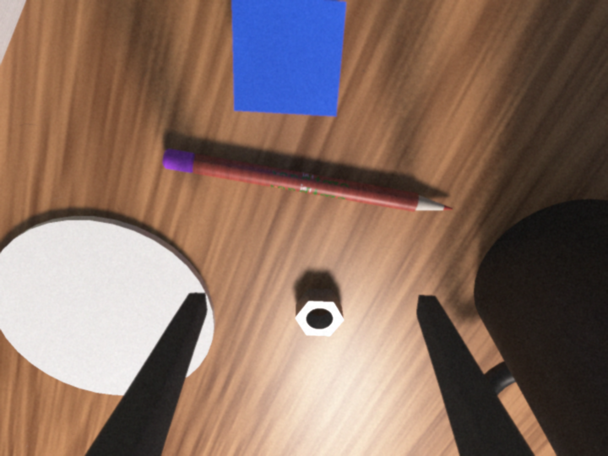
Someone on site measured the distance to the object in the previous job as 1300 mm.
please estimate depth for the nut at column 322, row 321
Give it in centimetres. 20.8 cm
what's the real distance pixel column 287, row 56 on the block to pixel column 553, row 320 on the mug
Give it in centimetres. 12.2 cm
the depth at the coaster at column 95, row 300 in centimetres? 20.3 cm
